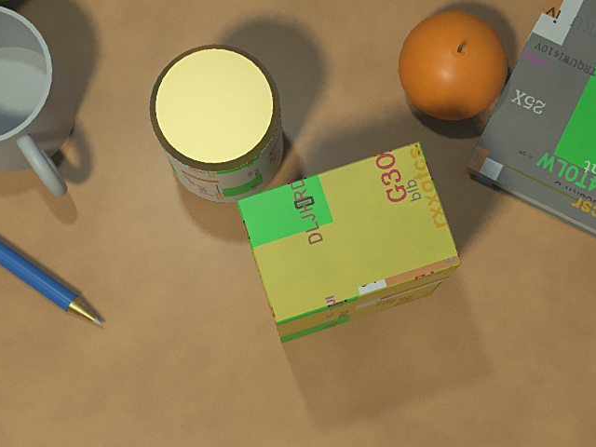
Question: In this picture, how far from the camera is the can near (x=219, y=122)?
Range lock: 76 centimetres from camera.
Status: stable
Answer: 76 centimetres

